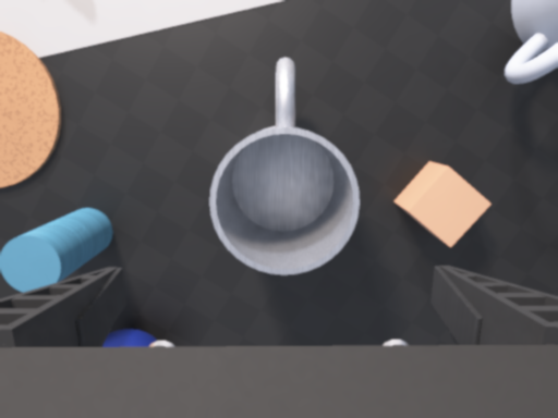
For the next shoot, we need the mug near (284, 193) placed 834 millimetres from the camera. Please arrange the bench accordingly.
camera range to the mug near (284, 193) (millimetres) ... 305
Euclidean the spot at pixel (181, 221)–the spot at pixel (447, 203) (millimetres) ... 173
